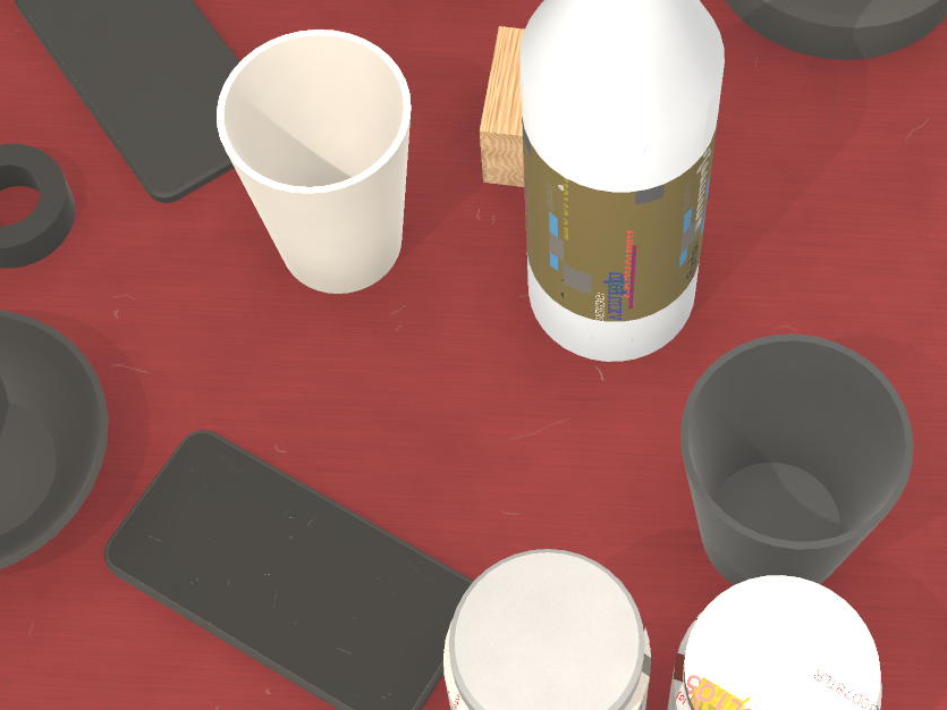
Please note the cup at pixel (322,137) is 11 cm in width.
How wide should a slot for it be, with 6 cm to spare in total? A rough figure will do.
17 cm
